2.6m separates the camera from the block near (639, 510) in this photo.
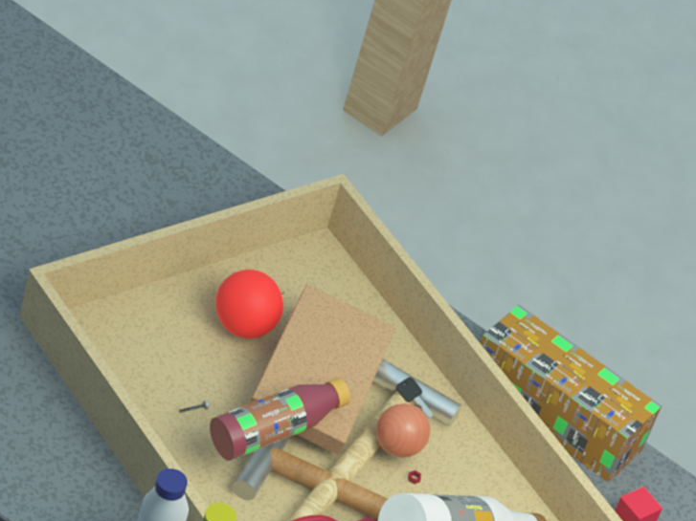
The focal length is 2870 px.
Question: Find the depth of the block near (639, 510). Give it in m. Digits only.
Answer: 2.6

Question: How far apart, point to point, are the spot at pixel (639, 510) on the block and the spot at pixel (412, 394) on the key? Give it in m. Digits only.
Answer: 0.23

